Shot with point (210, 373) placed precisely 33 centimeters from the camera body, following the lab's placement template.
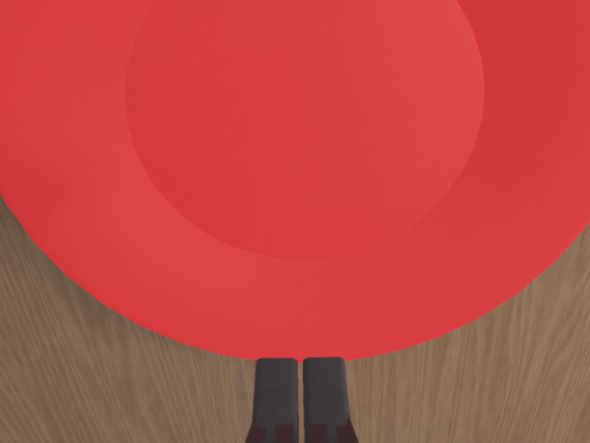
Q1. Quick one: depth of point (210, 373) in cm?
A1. 33 centimeters

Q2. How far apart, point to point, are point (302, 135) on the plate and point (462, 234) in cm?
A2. 9 centimeters

